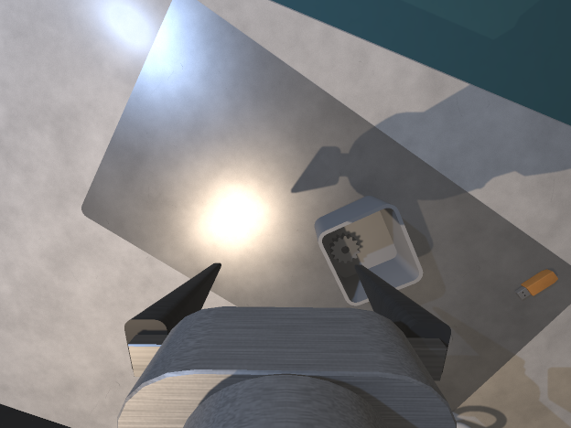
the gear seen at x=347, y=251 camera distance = 29.3 centimetres
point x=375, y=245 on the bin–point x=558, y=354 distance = 30.4 centimetres
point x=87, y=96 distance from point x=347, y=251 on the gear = 36.1 centimetres
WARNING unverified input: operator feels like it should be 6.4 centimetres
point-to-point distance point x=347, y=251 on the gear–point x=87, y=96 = 36.1 centimetres
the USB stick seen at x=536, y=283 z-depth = 29.1 centimetres
